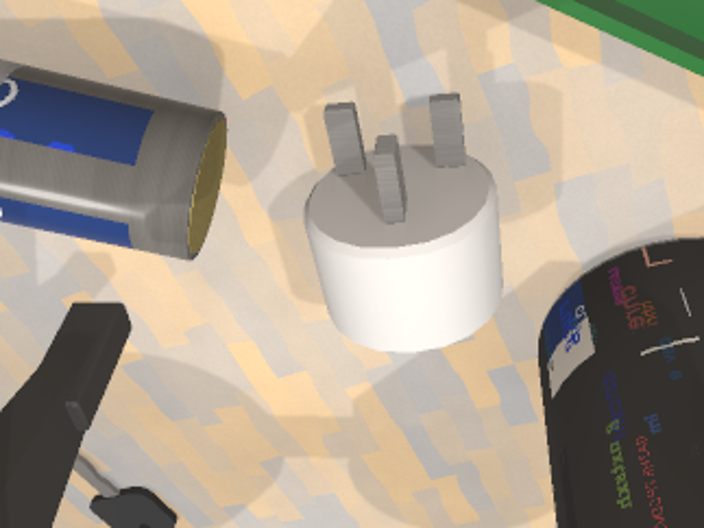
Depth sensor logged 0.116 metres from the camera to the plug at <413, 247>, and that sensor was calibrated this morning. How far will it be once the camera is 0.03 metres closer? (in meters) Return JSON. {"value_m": 0.086}
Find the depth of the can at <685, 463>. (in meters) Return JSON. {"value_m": 0.108}
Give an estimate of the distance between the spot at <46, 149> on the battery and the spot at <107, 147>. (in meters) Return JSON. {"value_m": 0.009}
